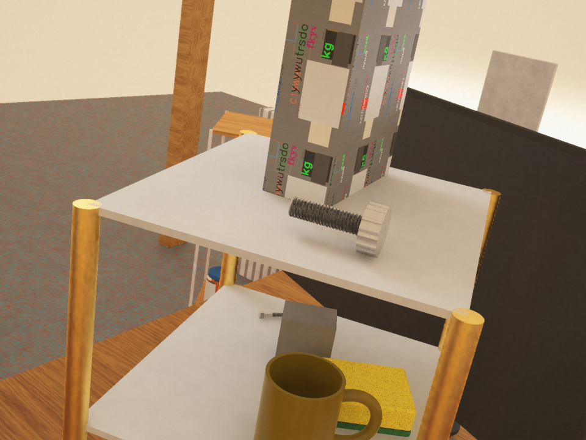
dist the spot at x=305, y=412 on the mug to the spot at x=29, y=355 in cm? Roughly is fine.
189 centimeters.
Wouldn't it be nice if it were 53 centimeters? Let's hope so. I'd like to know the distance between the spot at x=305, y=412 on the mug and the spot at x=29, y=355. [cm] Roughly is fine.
189 centimeters.
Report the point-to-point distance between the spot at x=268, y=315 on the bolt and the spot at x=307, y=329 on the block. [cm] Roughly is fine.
11 centimeters.
